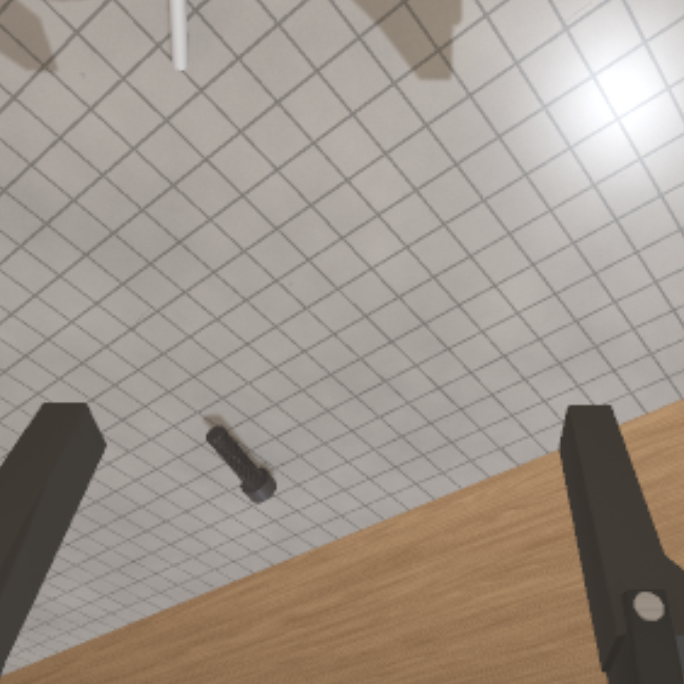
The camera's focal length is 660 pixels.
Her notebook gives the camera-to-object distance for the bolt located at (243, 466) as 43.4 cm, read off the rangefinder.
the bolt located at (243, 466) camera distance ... 43.4 cm
